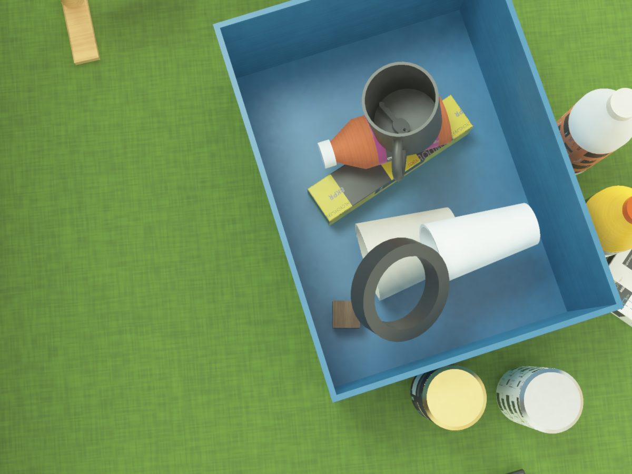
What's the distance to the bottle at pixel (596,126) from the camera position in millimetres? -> 877
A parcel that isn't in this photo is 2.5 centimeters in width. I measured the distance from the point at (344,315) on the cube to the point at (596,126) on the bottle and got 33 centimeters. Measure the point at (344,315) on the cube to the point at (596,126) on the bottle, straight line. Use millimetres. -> 330
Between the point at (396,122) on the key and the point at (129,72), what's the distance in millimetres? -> 338
